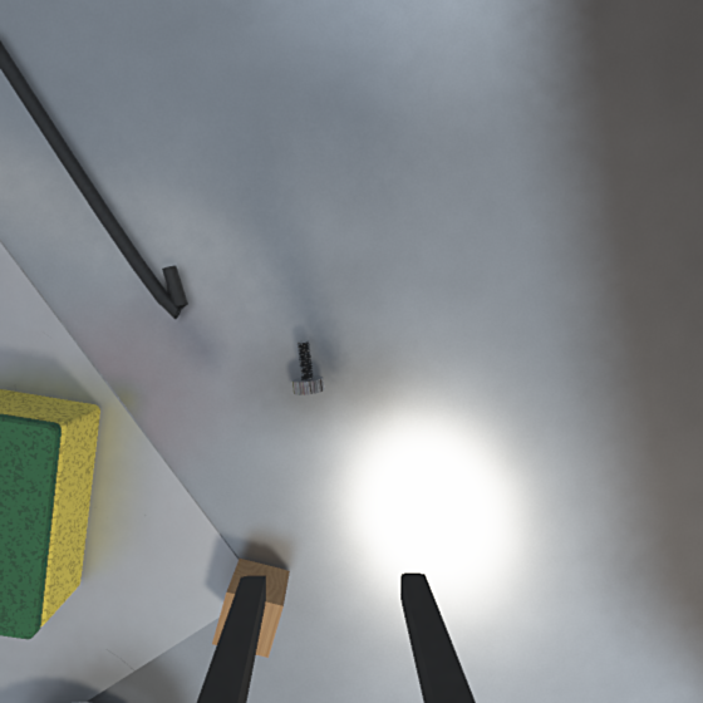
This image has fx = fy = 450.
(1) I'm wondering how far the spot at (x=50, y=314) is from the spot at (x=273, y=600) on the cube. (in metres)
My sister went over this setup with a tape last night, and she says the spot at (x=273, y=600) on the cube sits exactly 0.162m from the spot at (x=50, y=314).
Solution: 0.162m
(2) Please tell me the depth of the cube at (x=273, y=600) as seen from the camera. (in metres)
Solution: 0.199m
